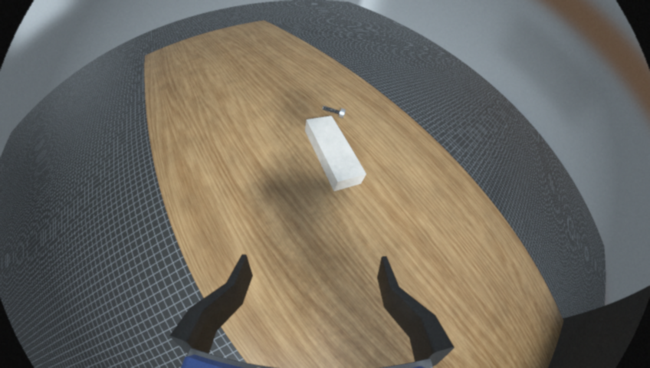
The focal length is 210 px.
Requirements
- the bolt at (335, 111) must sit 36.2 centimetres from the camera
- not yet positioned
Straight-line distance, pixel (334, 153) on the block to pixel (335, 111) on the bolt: 14.6 centimetres.
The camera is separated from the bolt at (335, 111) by 47.2 centimetres.
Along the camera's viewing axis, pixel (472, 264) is 33.7 centimetres out.
